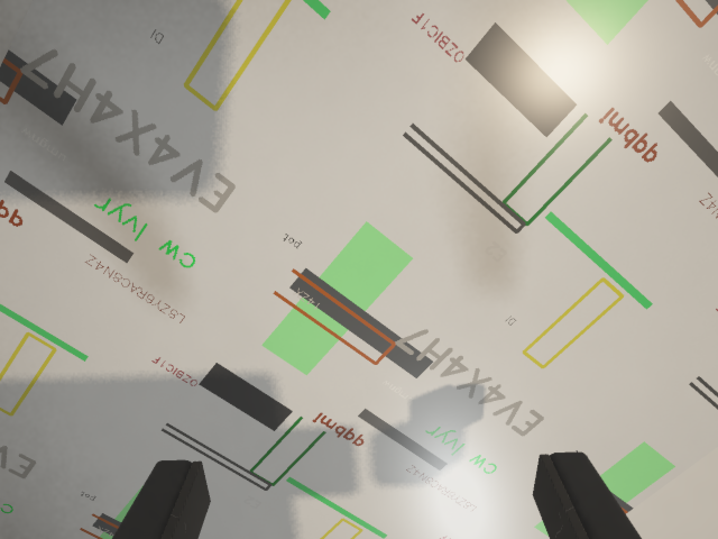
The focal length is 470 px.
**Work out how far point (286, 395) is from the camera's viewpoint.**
Approx. 133 mm.

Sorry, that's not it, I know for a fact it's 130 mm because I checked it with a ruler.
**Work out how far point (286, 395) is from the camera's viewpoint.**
130 mm.

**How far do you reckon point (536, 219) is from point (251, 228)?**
Approx. 68 mm.

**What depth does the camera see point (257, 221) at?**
Approx. 112 mm.

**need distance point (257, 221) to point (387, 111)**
Approx. 39 mm.

